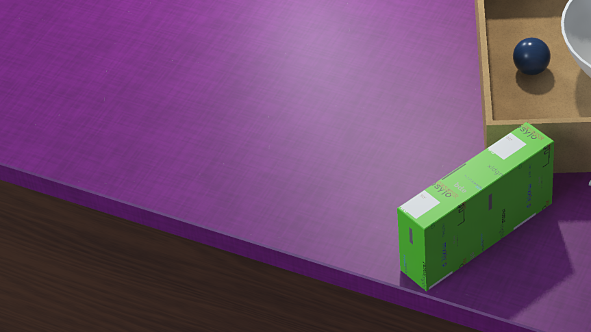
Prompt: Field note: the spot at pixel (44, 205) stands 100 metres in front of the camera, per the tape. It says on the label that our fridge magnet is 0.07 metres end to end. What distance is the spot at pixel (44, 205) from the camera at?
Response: 100 metres can't be right. It looks like about 2.9 metres.

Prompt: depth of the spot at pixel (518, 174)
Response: 1.75 metres

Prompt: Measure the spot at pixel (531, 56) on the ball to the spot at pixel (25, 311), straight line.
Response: 1.11 metres

